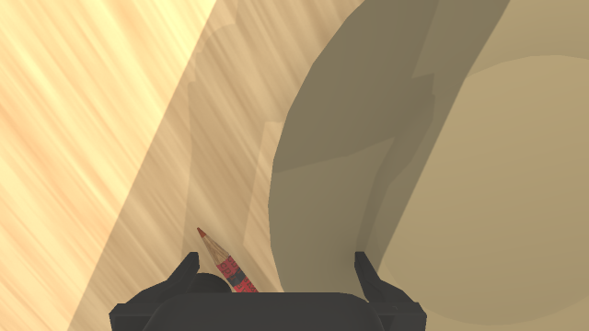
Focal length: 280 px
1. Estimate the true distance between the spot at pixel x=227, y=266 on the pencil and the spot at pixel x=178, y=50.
0.11 m
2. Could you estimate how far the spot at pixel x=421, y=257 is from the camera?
0.154 m
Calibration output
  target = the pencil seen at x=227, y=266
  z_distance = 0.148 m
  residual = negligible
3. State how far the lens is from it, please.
0.148 m
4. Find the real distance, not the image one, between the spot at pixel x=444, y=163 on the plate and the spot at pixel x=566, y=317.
0.123 m
